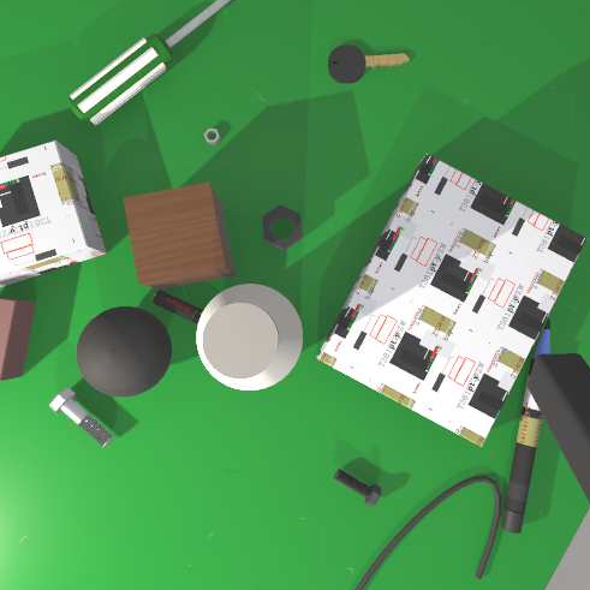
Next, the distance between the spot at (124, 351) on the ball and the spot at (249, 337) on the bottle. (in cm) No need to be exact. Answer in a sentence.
I get 12cm.

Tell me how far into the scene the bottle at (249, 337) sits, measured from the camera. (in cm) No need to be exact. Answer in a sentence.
Its depth is about 20cm.

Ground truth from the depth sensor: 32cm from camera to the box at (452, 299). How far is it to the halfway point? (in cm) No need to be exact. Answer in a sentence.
That comes to 16cm.

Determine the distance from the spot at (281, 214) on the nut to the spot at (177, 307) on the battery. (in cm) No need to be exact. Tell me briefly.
9cm

